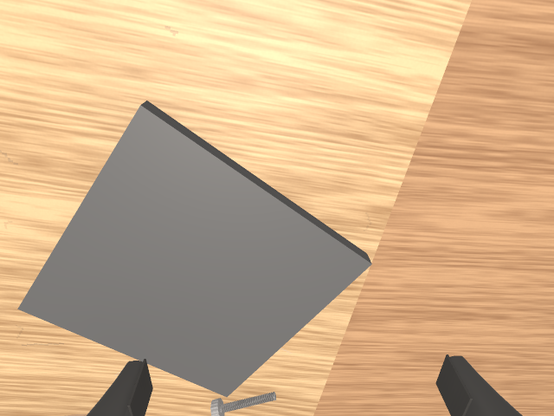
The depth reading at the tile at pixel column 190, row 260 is 12.6 centimeters.
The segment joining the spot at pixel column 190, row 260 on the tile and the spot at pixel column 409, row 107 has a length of 9.1 centimeters.
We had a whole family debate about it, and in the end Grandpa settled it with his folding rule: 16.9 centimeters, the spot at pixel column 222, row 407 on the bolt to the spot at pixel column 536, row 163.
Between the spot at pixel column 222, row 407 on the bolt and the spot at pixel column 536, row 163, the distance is 16.9 centimeters.
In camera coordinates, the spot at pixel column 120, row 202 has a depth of 11.3 centimeters.
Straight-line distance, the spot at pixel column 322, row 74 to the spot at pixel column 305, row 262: 6.5 centimeters.
